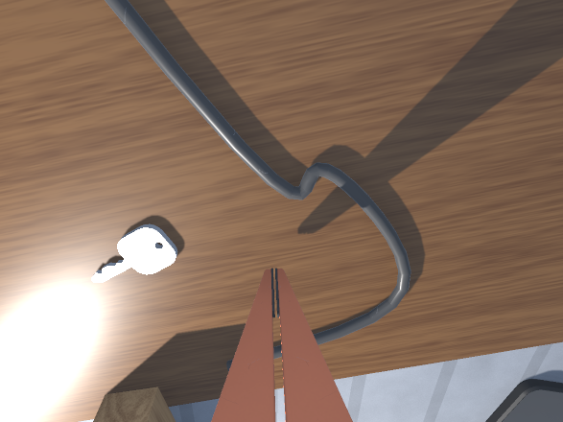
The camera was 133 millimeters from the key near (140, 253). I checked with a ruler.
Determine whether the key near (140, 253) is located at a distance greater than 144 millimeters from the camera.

No

